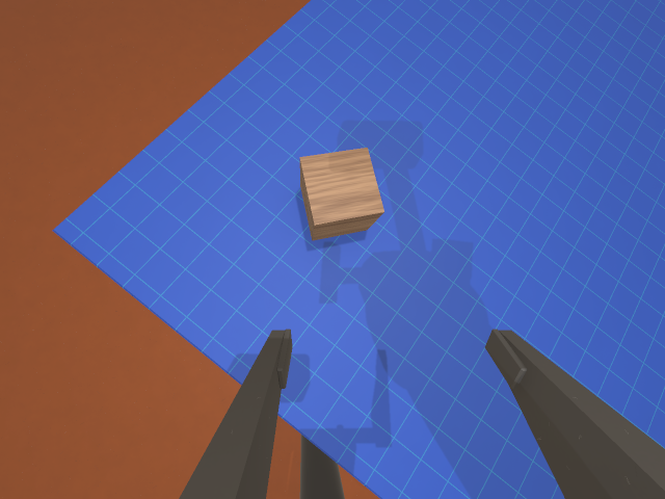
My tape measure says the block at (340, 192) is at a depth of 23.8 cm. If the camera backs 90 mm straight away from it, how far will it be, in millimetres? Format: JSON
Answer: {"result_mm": 328}
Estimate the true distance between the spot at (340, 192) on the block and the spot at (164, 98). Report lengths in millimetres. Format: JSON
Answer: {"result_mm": 1709}
